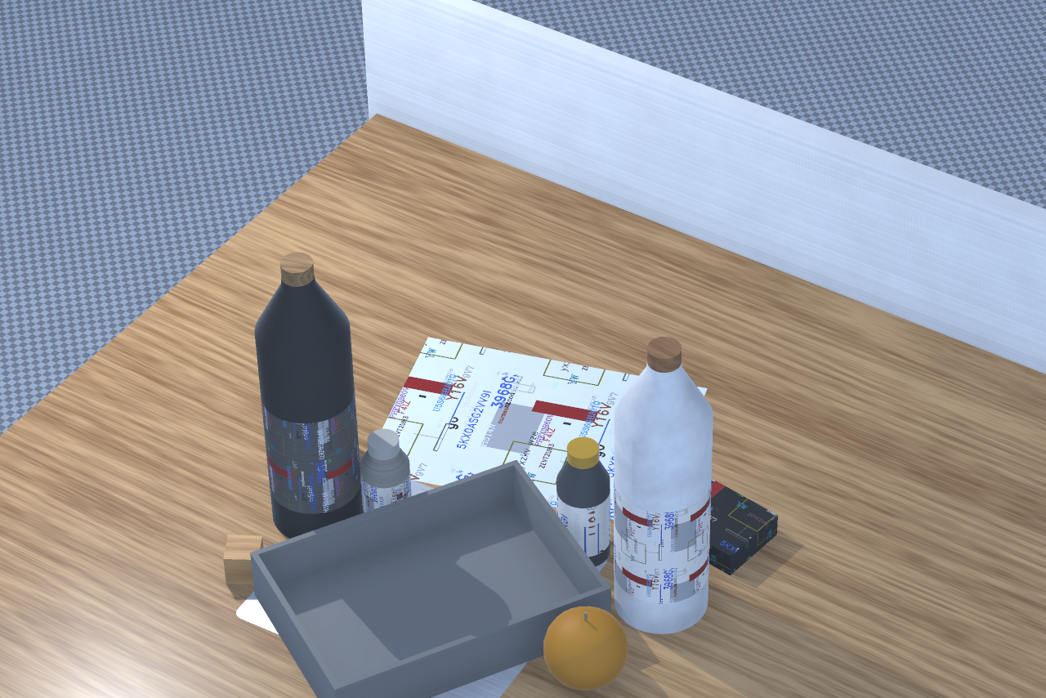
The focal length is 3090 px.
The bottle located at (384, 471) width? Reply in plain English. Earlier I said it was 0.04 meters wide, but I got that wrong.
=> The bottle located at (384, 471) has a width of 0.05 meters.
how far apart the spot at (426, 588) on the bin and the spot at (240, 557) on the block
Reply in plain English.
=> The direct distance between the spot at (426, 588) on the bin and the spot at (240, 557) on the block works out to 0.18 meters.
